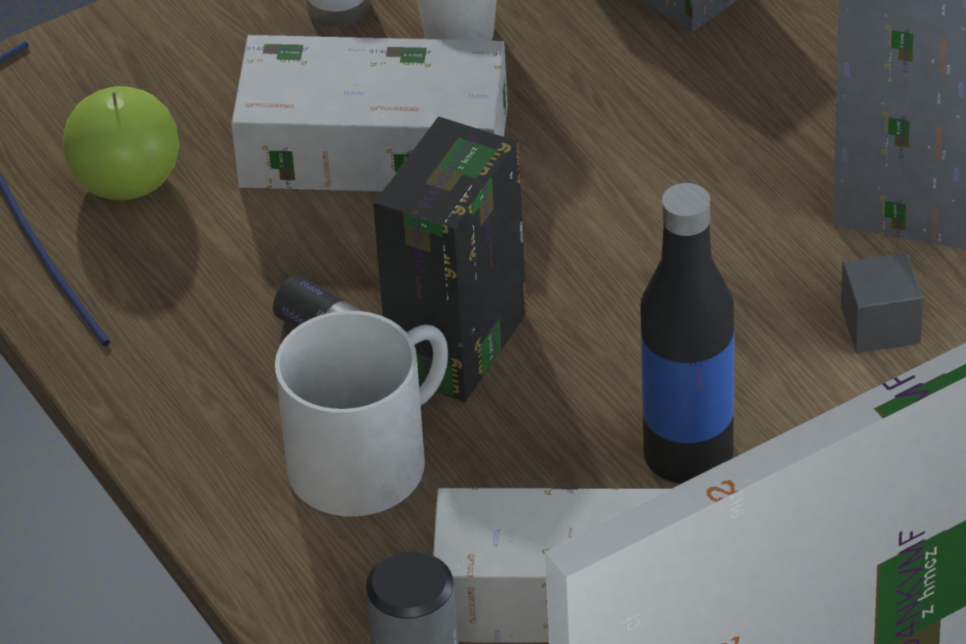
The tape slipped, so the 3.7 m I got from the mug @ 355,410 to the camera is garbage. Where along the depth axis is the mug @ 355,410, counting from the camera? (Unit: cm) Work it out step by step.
Actual span: about 9.9 cm
Edge pixels: (279, 398), (422, 428)
Span in pixels = sqrt((422 - 279)^2 + (428 - 398)^2) = 146 px
Focal length: about 4080 px
Depth = focal length * actual span / span in pixels = 4080 * 9.9 / 146 = 276.7 cm
